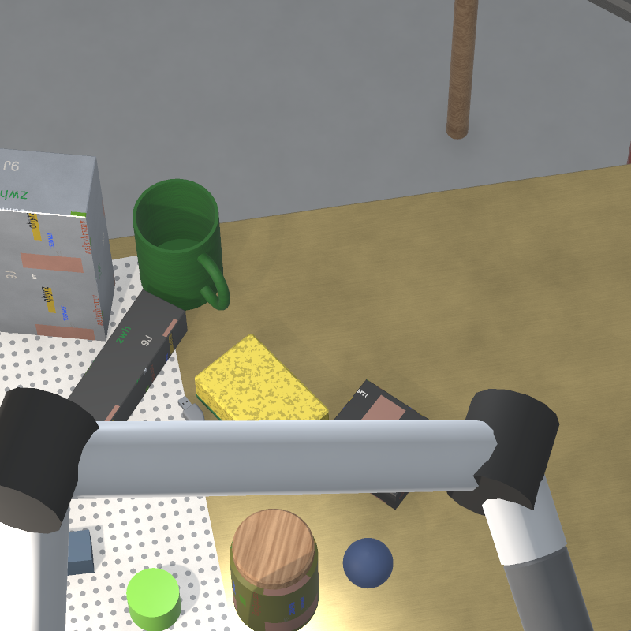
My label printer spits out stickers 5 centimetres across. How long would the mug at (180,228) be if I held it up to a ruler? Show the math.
Distance from the camera: about 238.1 cm
Edge pixels: (170, 179), (188, 309)
Span in pixels = sqrt((188 - 170)^2 + (309 - 179)^2) = 131 px
Focal length: about 2680 px
True span = distance from the camera * span in pixels / focal length = 238.1 * 131 / 2680 = 11.6 cm
